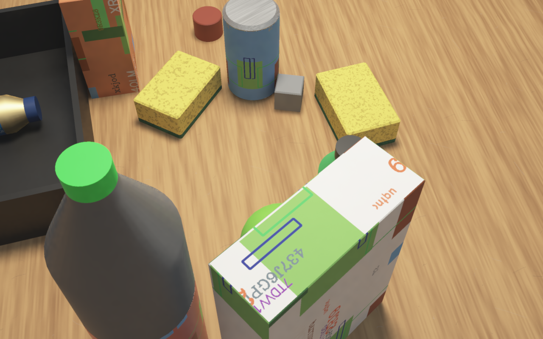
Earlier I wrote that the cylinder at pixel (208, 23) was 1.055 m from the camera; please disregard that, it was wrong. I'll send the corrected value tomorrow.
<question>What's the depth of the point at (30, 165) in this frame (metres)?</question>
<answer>0.709 m</answer>
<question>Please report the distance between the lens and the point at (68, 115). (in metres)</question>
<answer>0.754 m</answer>
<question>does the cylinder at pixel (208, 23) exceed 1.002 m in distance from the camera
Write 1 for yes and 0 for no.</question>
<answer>0</answer>
